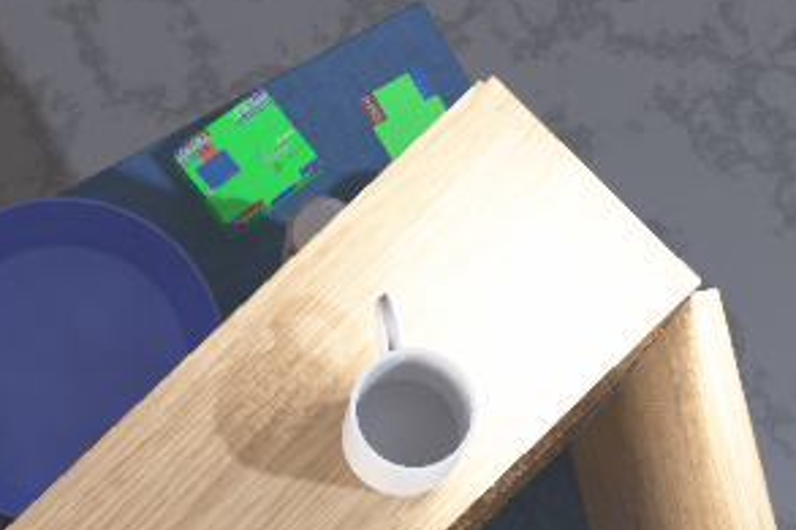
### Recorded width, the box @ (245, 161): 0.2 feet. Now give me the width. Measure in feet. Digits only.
0.2

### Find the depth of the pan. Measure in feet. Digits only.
5.3

